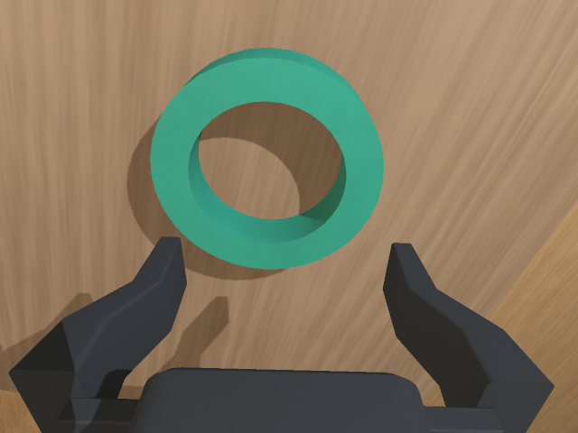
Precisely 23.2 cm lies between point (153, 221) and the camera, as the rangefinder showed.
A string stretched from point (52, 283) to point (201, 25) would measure 19.4 cm.
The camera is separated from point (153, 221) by 23.2 cm.
